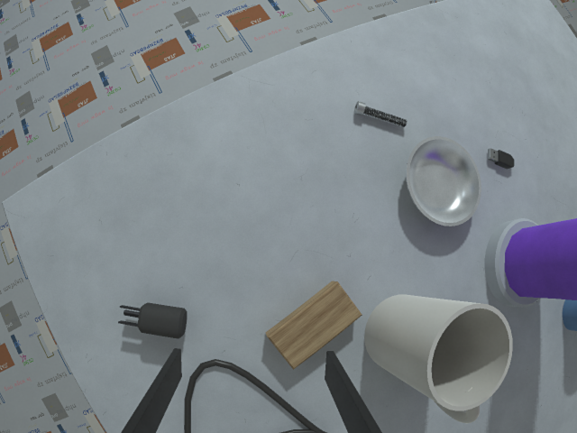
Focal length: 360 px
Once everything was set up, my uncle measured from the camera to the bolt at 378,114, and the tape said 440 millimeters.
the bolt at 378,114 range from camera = 440 millimeters
